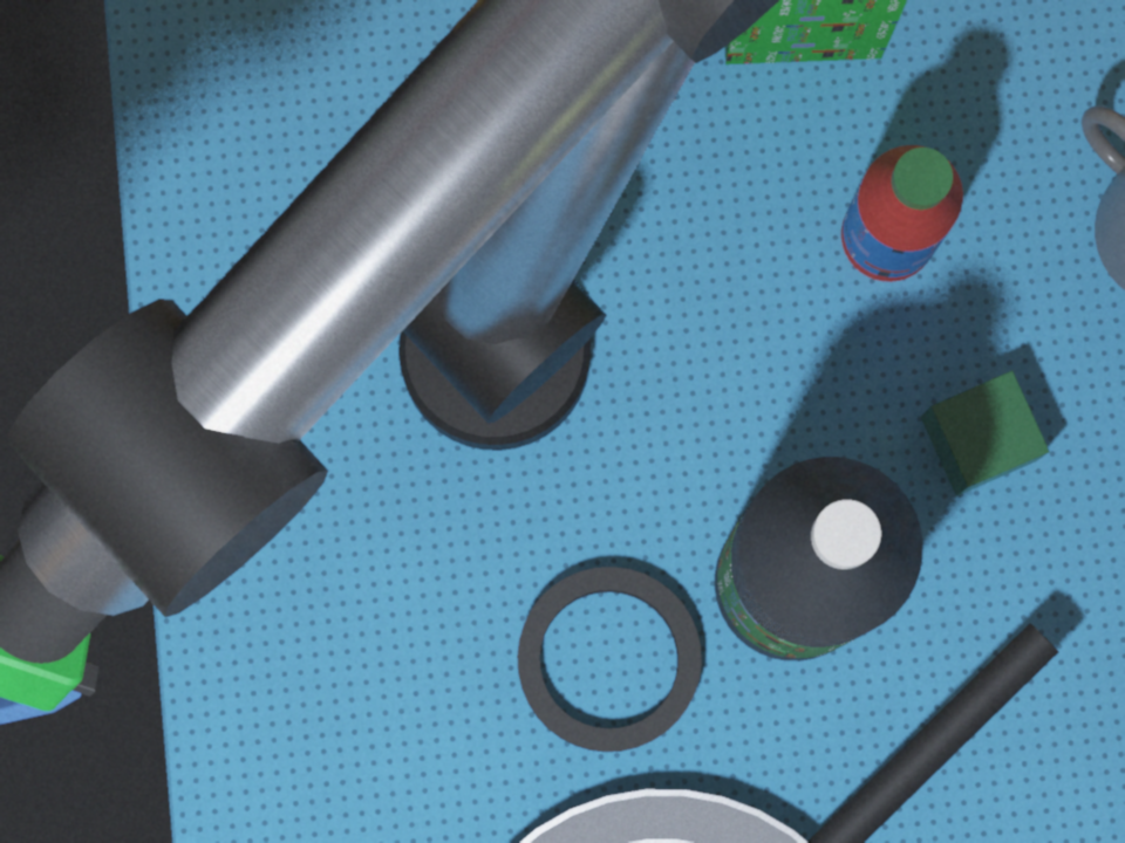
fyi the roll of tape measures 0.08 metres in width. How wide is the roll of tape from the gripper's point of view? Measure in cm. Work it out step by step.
Real size = 8.0 cm (given)
There's nothing to calculate: the width is 8.0 cm.
